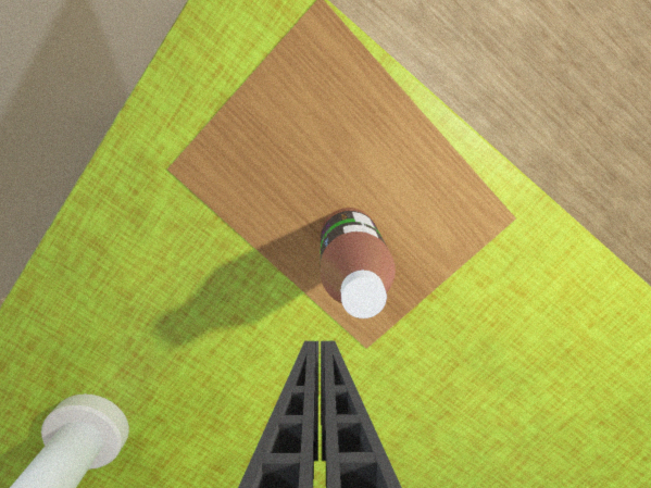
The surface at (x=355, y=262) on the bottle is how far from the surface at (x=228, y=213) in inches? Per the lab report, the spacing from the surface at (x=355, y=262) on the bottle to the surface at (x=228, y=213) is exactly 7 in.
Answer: From the surface at (x=355, y=262) on the bottle to the surface at (x=228, y=213) it is 7 in.
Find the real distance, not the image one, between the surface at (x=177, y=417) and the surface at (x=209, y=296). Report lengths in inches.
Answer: As the crow flies, the surface at (x=177, y=417) to the surface at (x=209, y=296) is 6.6 in.
